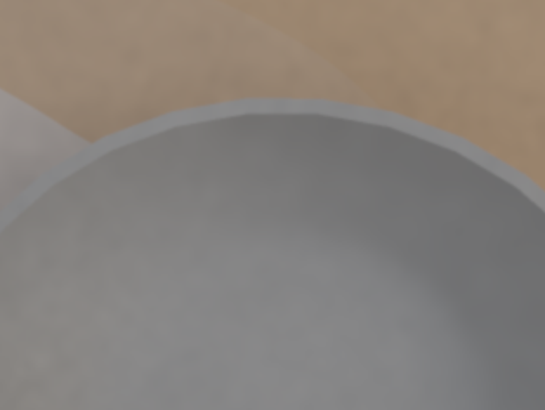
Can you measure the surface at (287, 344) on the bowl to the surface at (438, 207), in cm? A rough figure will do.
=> 6
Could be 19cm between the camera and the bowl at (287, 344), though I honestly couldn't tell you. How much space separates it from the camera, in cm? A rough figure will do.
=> 18
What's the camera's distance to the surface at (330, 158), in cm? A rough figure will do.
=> 15
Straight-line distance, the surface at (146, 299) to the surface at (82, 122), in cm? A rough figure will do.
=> 5
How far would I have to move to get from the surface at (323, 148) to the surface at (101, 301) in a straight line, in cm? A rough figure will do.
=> 7
